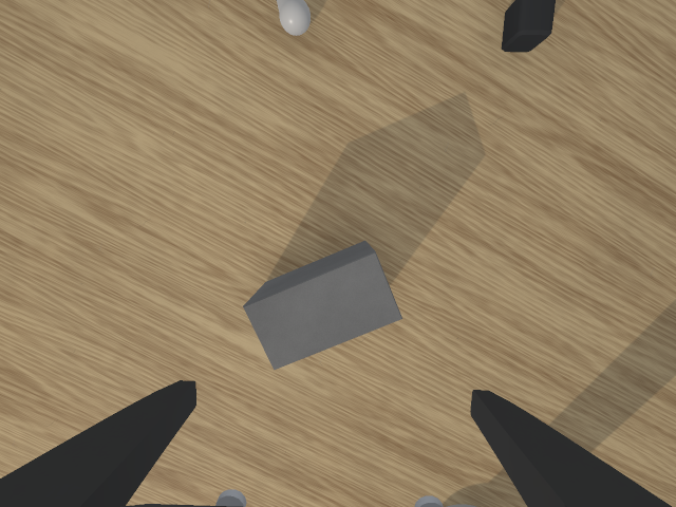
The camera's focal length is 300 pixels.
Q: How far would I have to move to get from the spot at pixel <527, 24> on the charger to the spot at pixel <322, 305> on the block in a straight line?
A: Just about 24.9 cm.
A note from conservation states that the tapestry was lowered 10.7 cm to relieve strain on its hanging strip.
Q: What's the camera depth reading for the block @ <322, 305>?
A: Somewhere near 20.4 cm.
